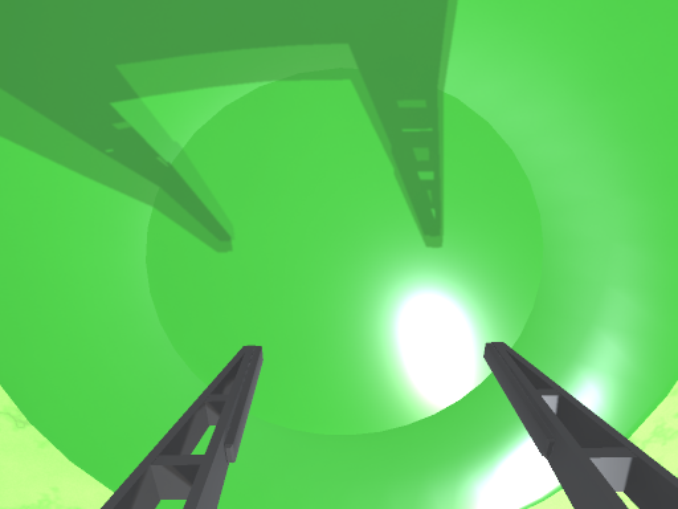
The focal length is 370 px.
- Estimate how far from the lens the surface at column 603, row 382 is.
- around 13.1 cm
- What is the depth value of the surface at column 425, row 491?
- around 15 cm
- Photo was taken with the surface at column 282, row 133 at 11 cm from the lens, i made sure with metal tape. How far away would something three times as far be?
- 33 cm
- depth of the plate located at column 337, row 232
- around 12.1 cm
